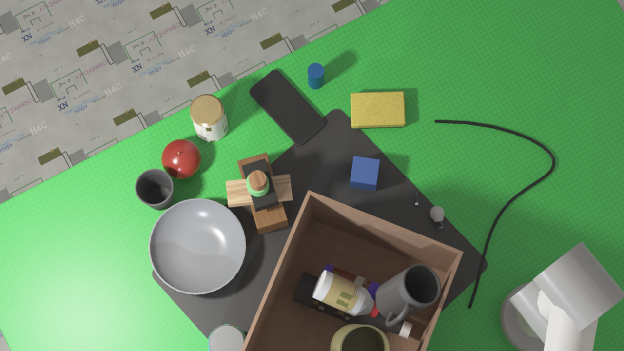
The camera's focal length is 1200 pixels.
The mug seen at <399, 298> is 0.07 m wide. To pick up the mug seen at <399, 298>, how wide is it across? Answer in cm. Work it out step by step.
Actual size = 7.0 cm, as given
No estimate is needed, so the answer is 7.0 cm.
